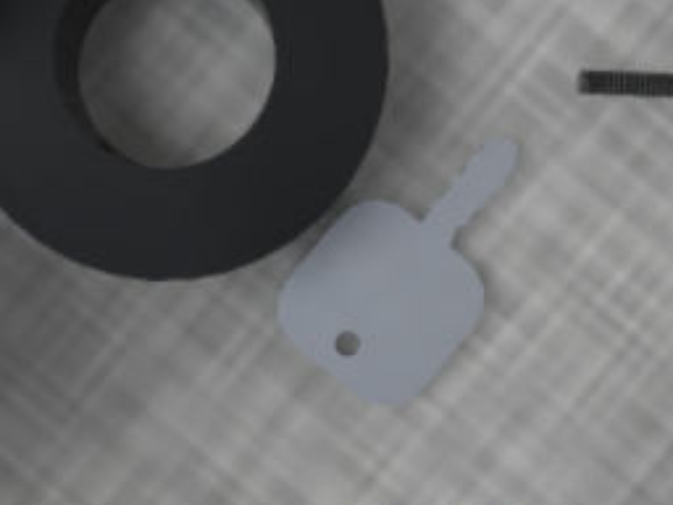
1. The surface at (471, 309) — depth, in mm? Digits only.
179
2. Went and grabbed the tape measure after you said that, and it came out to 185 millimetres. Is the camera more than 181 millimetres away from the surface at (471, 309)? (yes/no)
yes
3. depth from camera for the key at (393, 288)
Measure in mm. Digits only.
184
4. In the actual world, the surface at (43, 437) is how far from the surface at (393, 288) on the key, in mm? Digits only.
64
